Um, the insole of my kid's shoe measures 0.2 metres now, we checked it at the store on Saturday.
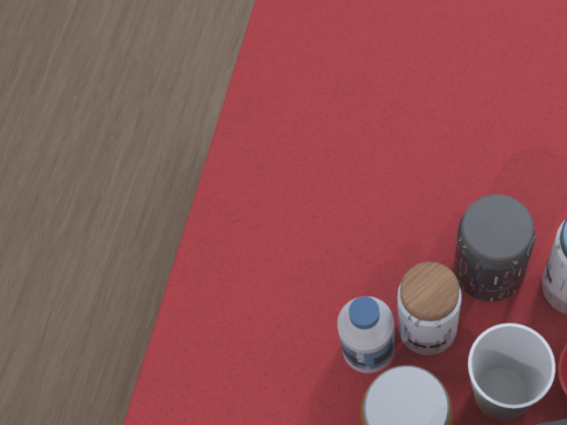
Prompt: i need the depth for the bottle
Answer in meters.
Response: 0.934 metres

